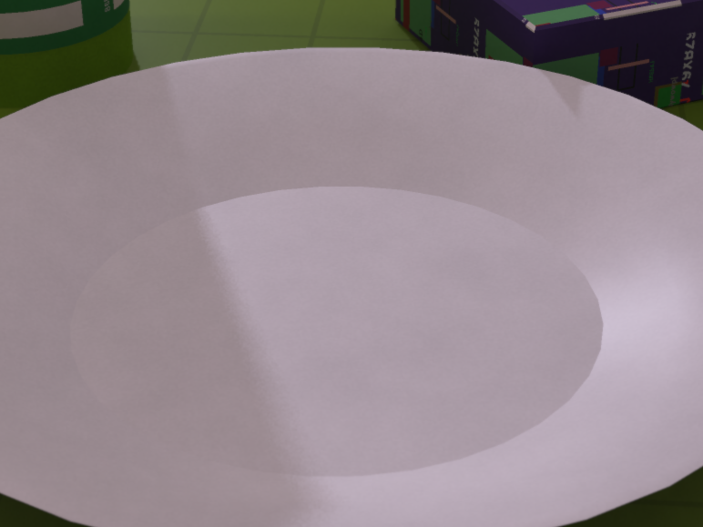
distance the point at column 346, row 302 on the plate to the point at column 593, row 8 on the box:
12 cm
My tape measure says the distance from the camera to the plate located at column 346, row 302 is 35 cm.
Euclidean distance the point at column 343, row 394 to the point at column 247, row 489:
4 cm
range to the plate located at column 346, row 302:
35 cm
